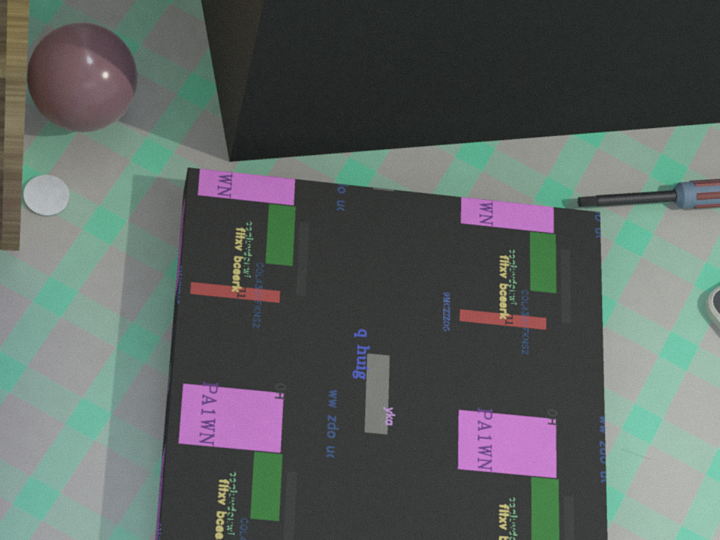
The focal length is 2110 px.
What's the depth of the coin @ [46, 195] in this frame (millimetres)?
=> about 1087 mm
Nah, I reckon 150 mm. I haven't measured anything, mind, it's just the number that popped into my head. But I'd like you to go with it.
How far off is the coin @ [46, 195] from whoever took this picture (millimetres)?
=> about 1087 mm
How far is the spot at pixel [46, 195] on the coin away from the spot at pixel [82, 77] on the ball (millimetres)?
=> about 67 mm
